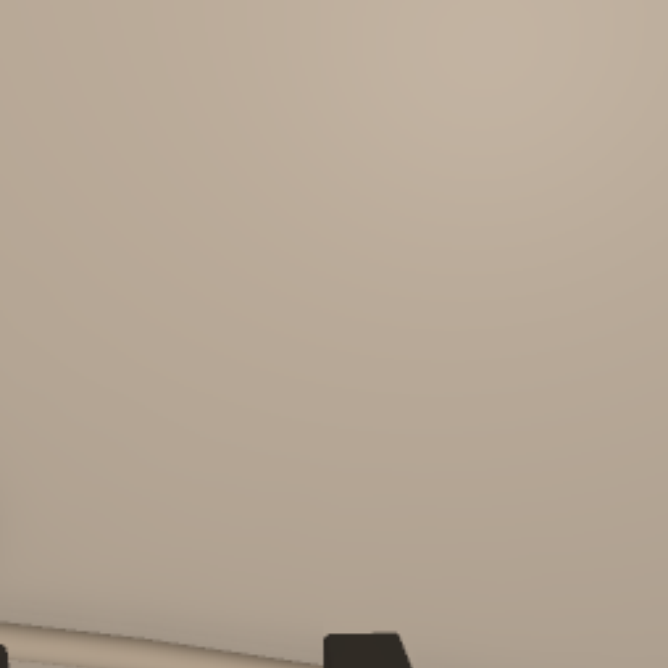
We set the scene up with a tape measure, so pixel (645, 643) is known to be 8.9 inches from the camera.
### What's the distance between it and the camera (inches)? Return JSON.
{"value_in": 8.9}

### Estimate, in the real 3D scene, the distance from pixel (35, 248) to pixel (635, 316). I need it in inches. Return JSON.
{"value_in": 4.8}

